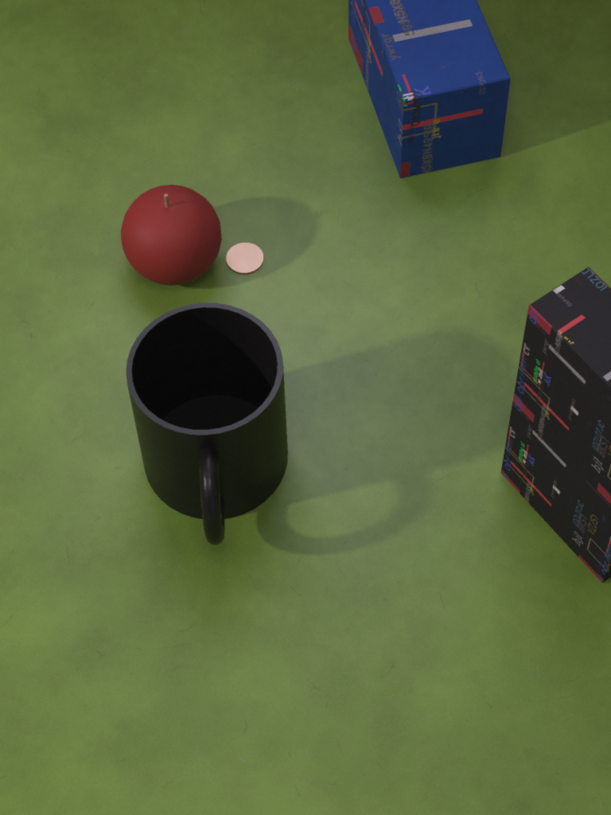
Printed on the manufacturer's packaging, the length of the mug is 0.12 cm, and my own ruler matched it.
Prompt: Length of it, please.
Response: It looks closer to 0.124 m, so I'd double-check that 0.12 cm.

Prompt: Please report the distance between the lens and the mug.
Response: 0.975 m

